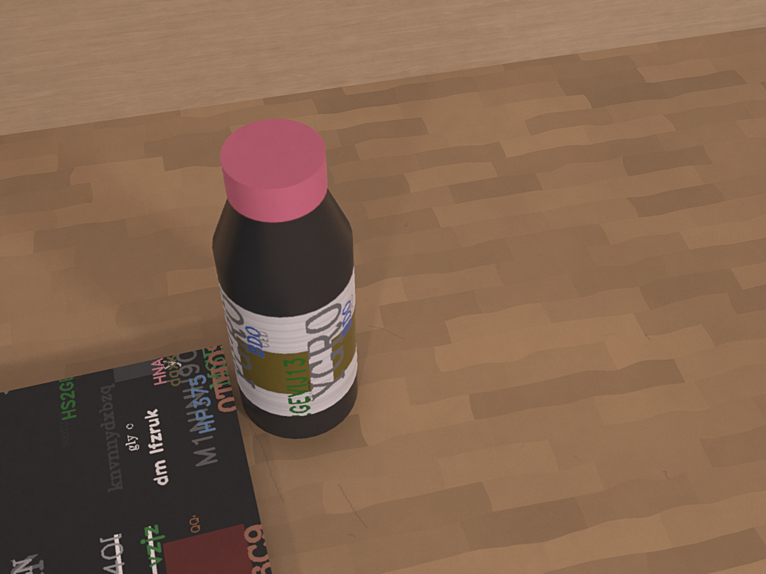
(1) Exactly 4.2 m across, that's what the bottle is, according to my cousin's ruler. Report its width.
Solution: That 4.2 m doesn't fit this picture. I'd estimate 4.2 cm.
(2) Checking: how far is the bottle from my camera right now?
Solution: 29.3 cm
